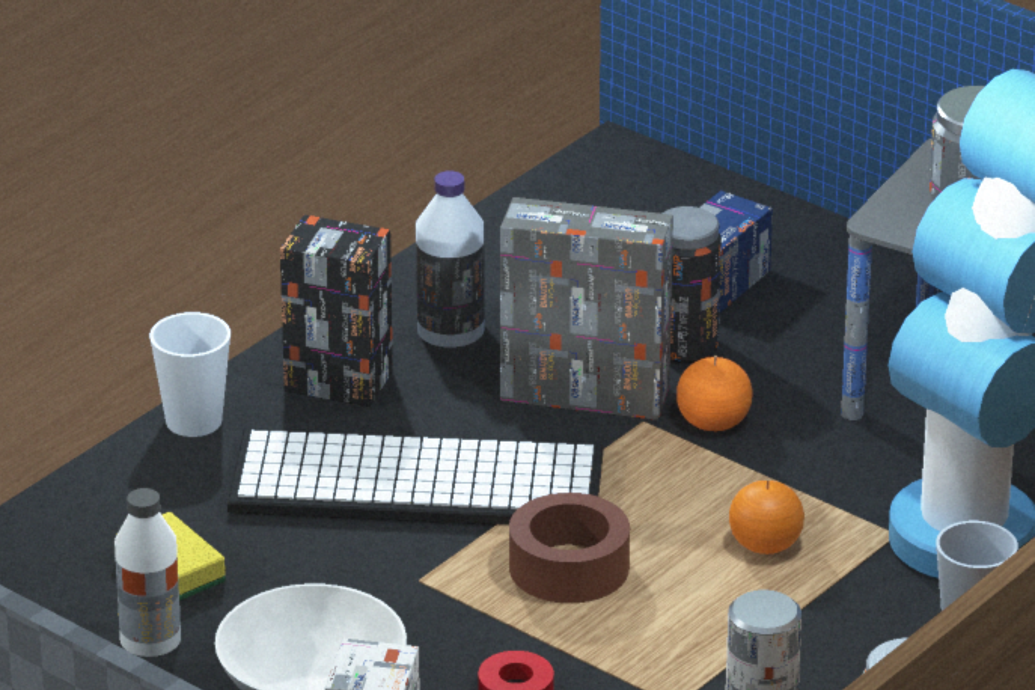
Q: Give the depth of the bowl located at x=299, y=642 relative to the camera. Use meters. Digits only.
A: 4.42
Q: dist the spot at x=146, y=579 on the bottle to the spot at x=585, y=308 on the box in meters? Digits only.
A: 0.58
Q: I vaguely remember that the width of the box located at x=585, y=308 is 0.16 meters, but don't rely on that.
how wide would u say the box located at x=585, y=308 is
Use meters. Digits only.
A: 0.17
